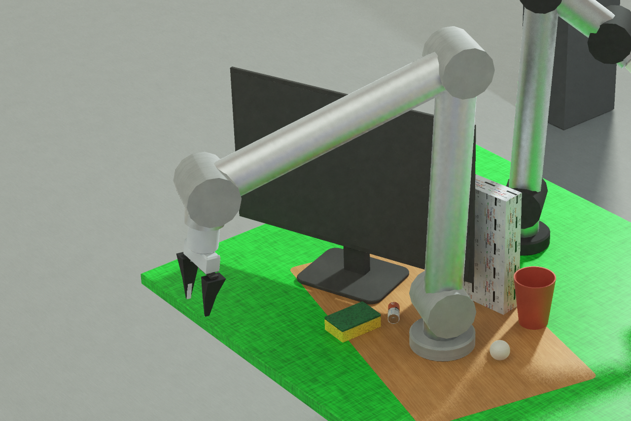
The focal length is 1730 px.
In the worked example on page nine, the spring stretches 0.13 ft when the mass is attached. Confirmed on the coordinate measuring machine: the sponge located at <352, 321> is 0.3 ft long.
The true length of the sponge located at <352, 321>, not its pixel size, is 0.3 ft.
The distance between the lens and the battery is 9.8 ft.
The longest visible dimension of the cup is 0.4 ft.
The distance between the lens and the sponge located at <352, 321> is 9.7 ft.
